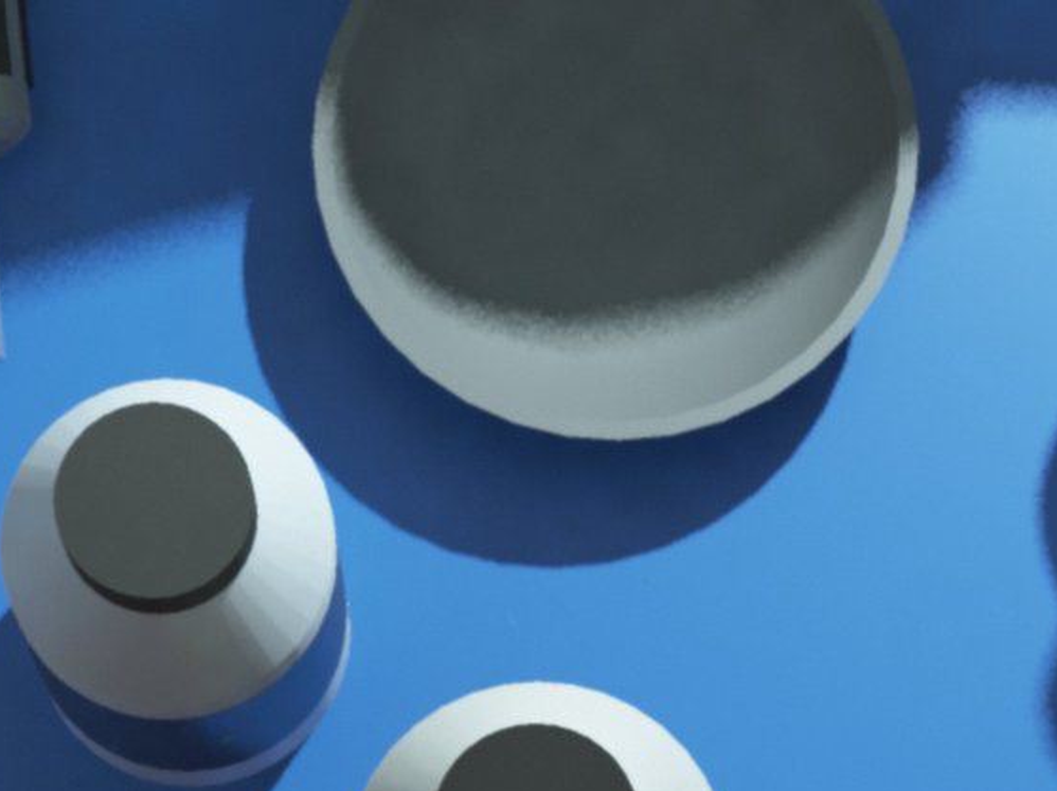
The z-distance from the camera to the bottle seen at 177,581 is 39.8 inches.
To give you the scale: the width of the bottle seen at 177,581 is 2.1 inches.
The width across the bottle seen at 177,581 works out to 2.1 inches.
